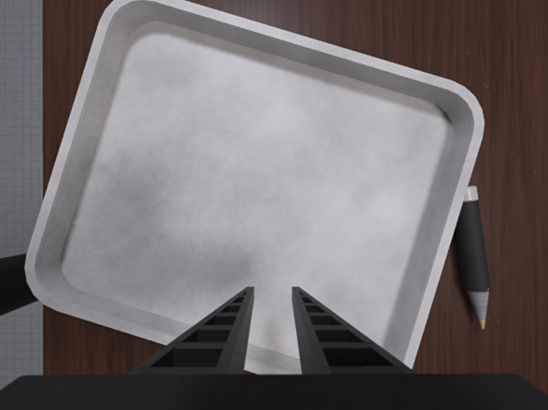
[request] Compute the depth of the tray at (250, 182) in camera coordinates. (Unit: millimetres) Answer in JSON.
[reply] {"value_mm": 225}
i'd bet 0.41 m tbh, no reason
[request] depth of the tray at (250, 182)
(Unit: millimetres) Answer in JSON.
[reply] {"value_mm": 225}
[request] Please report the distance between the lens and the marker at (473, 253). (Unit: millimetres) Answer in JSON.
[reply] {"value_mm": 208}
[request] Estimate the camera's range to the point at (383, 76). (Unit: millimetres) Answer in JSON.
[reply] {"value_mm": 207}
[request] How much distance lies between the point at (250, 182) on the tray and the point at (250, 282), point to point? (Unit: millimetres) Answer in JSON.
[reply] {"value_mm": 87}
